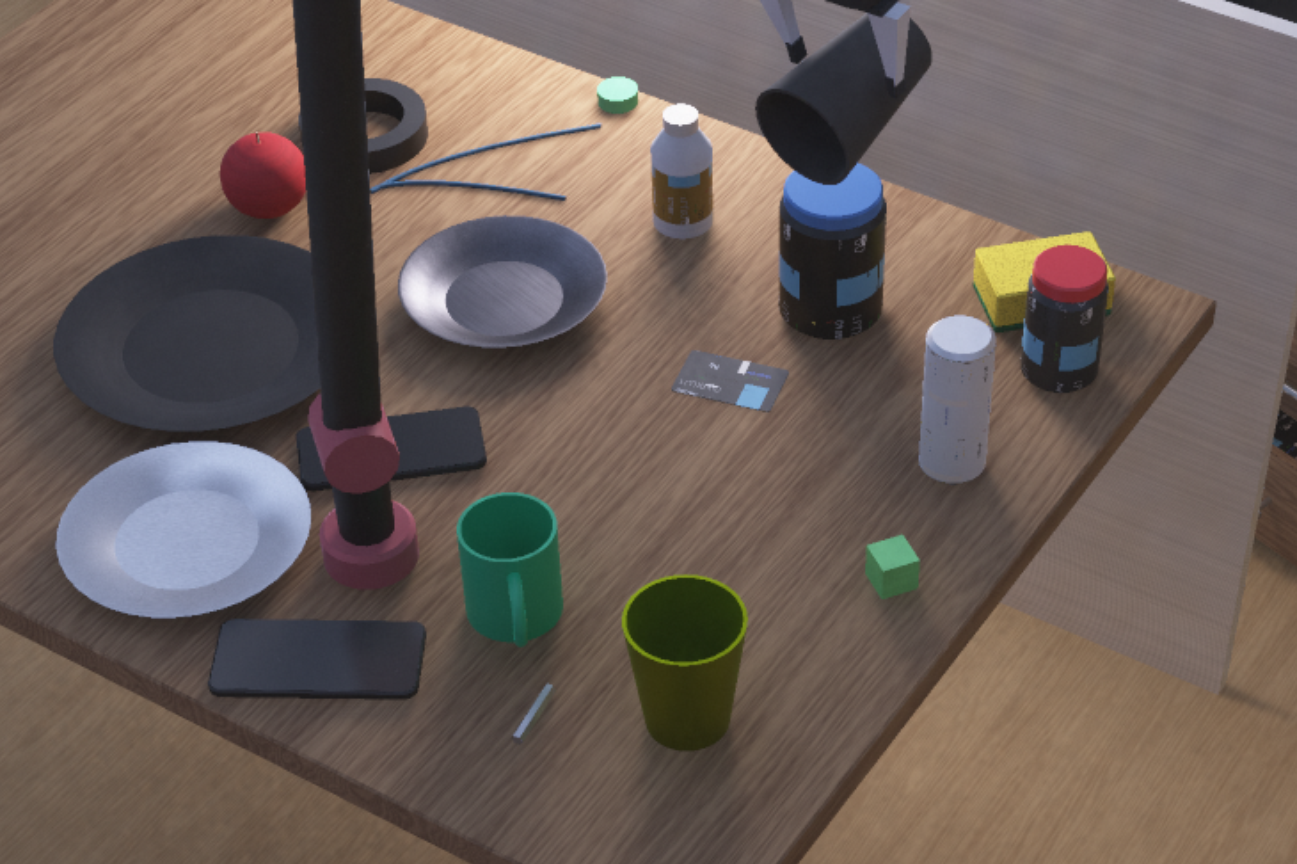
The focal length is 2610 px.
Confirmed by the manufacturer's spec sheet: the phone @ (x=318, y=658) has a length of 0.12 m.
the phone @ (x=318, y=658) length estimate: 0.12 m
